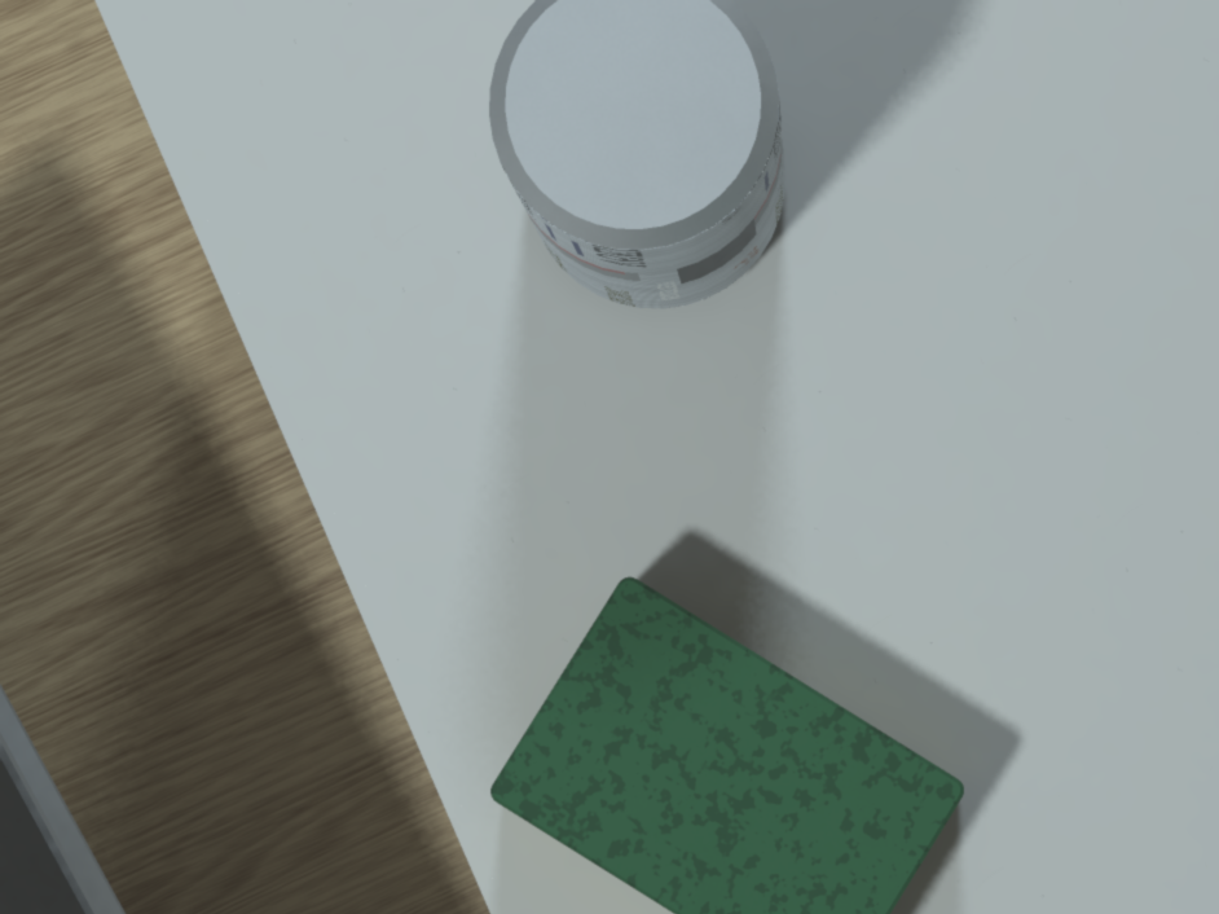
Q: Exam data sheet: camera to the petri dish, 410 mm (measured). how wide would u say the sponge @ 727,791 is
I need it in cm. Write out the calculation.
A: Depth ≈ 96.3 cm
Edges: (658, 902), (797, 679)
Span in the image = √((797 − 658)² + (902 − 679)²) = 263 px
Focal length ≈ 3930 px
Real span = depth × span in the image ÷ focal length = 96.3 × 263 ÷ 3930 = 6.4 cm
